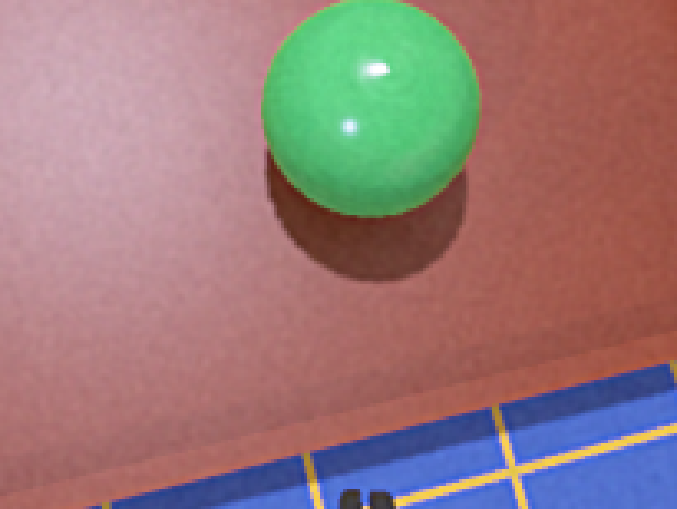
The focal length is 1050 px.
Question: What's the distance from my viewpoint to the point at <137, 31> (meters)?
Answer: 0.224 m.

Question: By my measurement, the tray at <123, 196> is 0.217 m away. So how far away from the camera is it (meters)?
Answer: 0.217 m.

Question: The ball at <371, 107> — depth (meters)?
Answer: 0.186 m.

